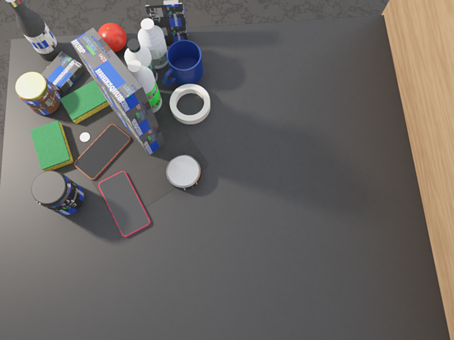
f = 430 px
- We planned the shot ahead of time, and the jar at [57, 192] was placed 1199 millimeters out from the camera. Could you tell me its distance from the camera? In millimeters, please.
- 1199 millimeters
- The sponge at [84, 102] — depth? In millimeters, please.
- 1403 millimeters
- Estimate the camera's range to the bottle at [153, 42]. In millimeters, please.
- 1339 millimeters
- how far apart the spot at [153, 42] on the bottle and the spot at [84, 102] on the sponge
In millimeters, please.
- 303 millimeters
